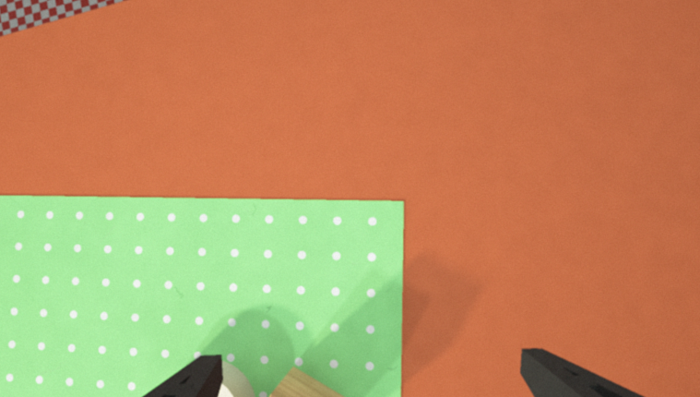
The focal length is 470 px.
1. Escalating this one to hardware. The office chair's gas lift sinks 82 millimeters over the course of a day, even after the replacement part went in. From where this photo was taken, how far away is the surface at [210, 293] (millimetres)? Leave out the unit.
251
